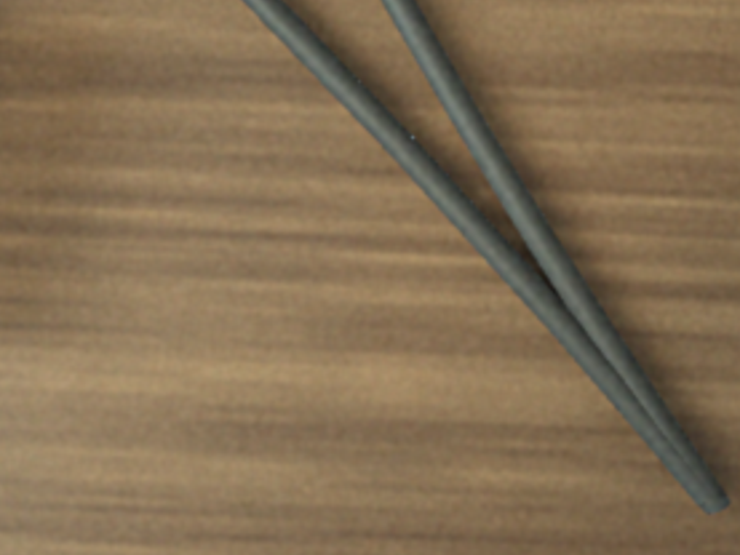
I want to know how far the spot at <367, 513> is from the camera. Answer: Around 18.4 centimetres.
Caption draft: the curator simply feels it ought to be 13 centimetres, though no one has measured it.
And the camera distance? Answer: It's 18.4 centimetres away.
